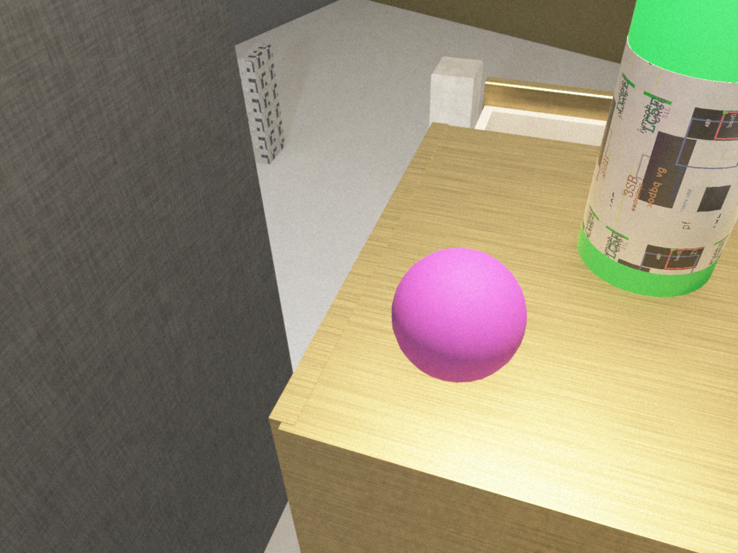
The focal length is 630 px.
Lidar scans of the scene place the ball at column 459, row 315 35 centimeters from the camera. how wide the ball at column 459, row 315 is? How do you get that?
Distance from the camera ≈ 35.0 cm (from the question)
Endpoints: (391, 318), (526, 312)
Apparent size = √((526 − 391)² + (318 − 312)²) = 135 px
True size = distance from the camera × apparent size ÷ focal length = 35.0 × 135 ÷ 630 = 7.5 cm
